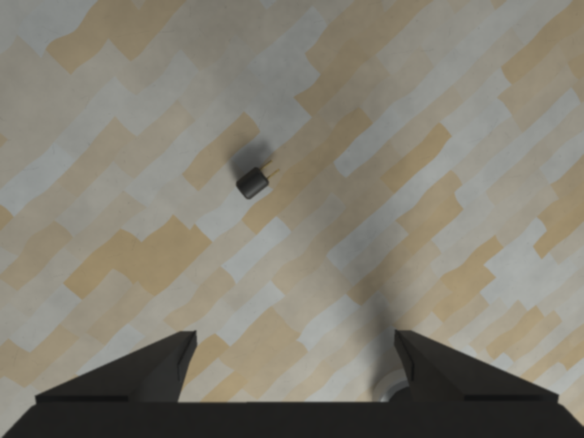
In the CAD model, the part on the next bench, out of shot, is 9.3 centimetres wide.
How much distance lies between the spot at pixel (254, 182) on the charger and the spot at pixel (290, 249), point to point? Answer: 10.3 centimetres
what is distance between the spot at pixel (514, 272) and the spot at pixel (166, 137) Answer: 48.7 centimetres
